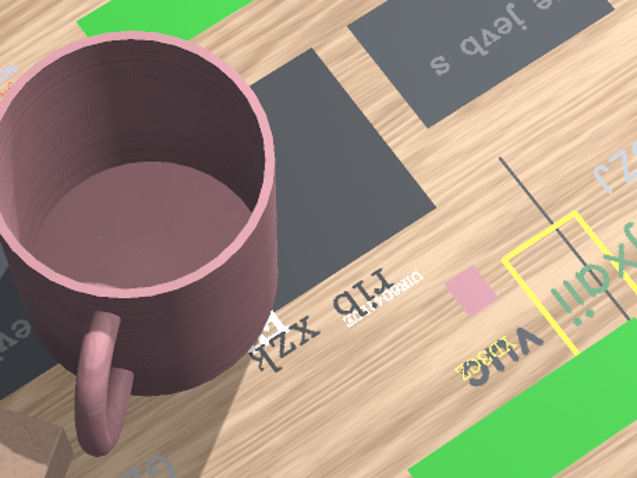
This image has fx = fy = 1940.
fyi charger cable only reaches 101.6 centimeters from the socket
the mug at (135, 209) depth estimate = 70.2 centimeters
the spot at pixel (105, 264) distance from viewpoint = 69.3 centimeters
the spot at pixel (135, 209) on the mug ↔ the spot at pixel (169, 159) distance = 2.2 centimeters
